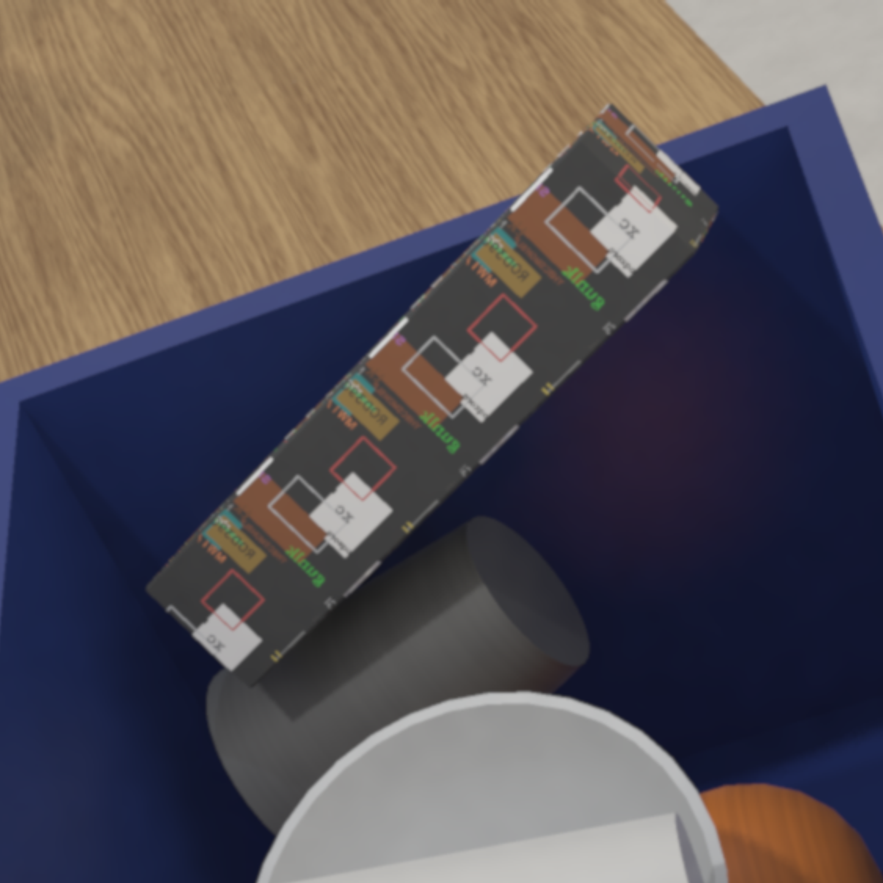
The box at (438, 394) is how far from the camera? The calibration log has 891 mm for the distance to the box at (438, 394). 891 mm
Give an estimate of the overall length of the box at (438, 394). 238 mm
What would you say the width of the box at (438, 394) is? 54 mm
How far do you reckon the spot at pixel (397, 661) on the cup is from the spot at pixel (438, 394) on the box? 114 mm
